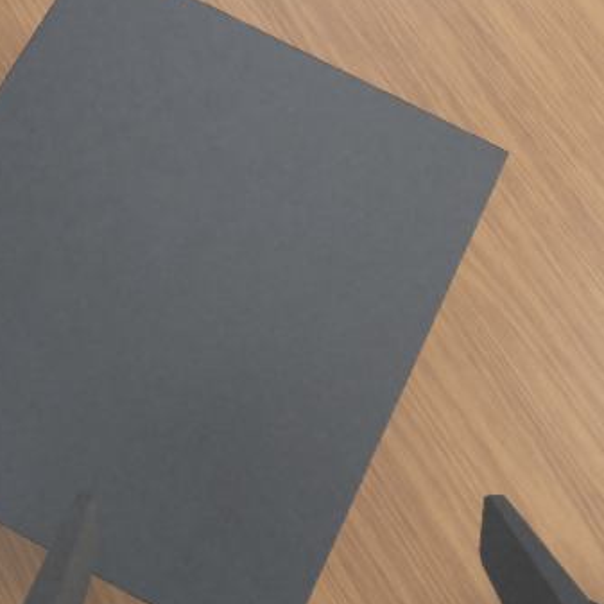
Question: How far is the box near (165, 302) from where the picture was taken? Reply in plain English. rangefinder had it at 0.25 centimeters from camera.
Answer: It looks closer to 21.4 centimeters, so I'd double-check that 0.25 centimeters.

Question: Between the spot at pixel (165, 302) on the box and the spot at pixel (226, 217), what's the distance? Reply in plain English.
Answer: I get 3.1 centimeters.

